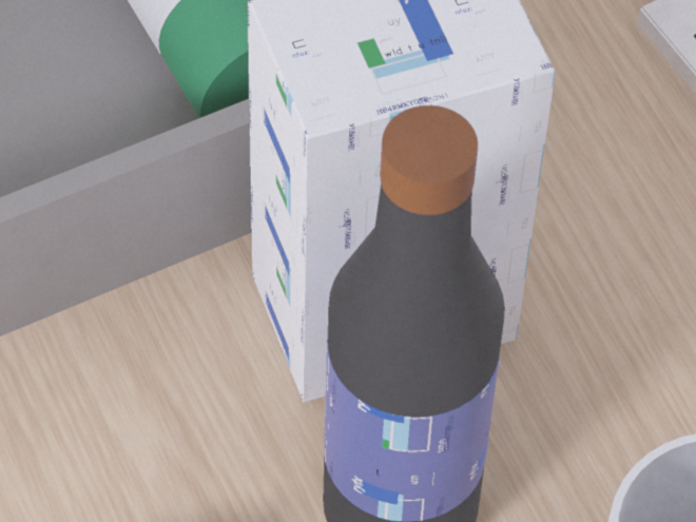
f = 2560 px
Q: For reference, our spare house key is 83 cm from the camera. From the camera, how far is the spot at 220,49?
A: approximately 102.8 cm
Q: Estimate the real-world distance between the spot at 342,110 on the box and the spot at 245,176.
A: approximately 15.5 cm
